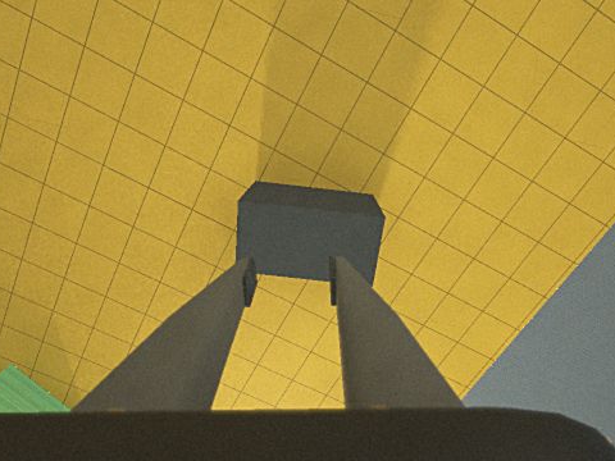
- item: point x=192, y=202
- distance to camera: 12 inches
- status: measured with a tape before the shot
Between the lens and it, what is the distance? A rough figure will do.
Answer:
12 inches.
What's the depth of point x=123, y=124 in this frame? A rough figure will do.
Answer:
About 11 inches.
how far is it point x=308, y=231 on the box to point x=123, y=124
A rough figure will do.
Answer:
About 7 inches.
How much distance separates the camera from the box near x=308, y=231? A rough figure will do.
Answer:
About 9 inches.
